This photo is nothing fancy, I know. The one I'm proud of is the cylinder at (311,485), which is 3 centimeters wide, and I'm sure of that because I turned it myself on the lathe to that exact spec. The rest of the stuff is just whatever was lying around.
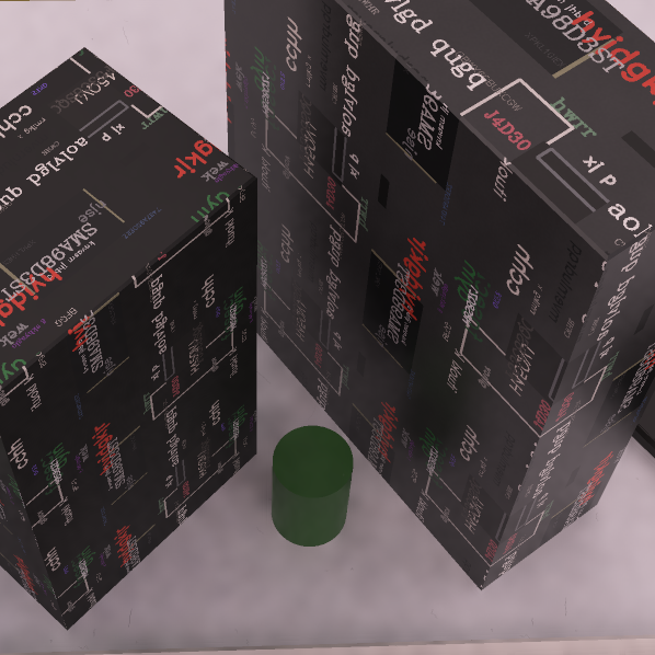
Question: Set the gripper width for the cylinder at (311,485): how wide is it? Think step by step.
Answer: True size ≈ 3.0 cm, as given
Answer: 3.0 cm
